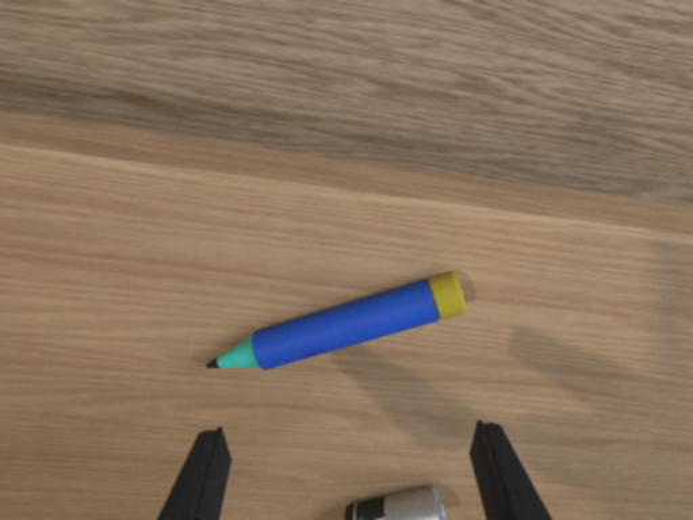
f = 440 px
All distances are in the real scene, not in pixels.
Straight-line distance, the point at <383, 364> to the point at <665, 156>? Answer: About 0.863m, straight-line.
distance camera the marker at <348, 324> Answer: It's roughly 0.151m from the lens.
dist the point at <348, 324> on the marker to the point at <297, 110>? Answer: Close to 0.64m.
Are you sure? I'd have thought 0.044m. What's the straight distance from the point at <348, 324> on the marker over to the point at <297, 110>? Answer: Close to 0.64m.
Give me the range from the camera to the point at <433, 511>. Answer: Maybe 0.22m.
